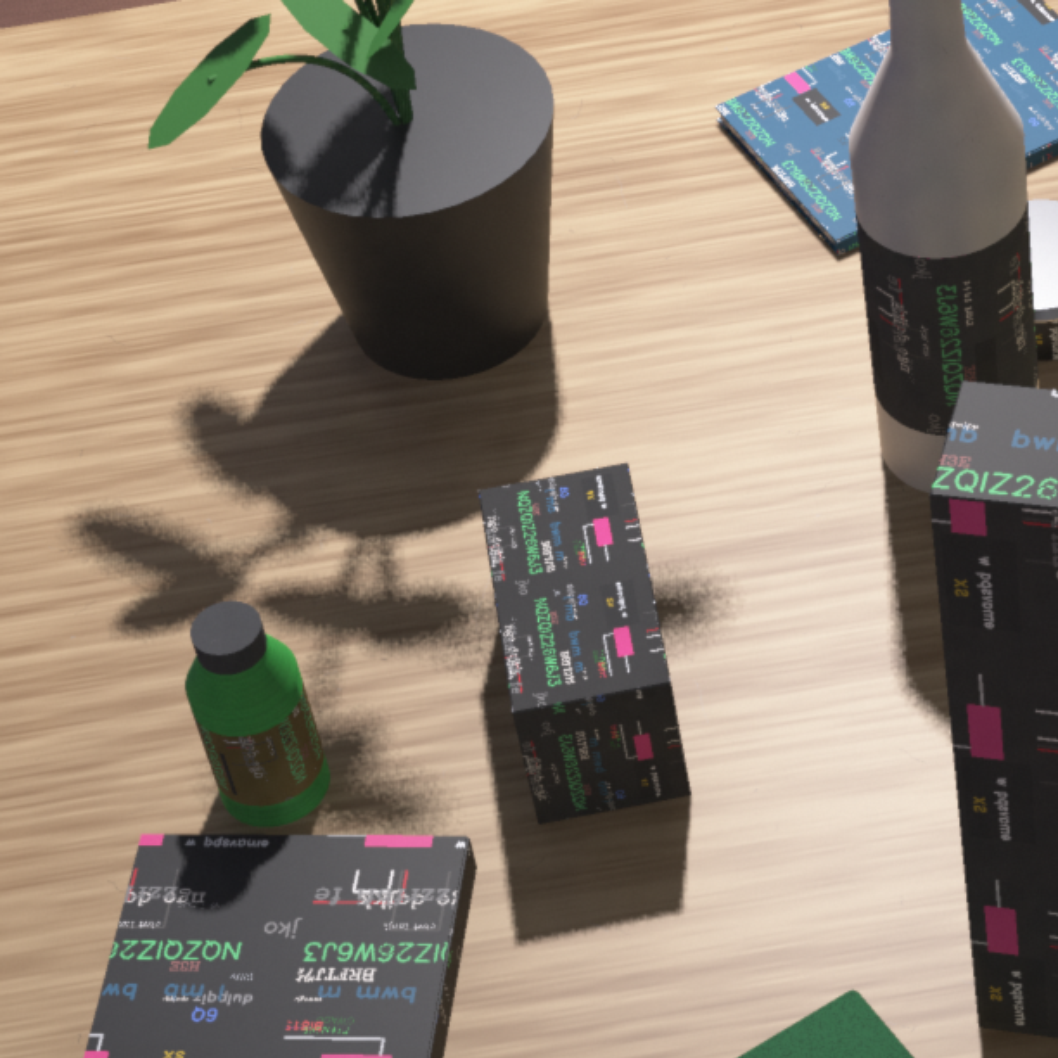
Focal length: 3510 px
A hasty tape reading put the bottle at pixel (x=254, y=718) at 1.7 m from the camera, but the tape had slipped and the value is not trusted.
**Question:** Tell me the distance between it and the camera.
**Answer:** 1.47 m

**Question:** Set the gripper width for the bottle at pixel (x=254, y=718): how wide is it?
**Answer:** 0.05 m

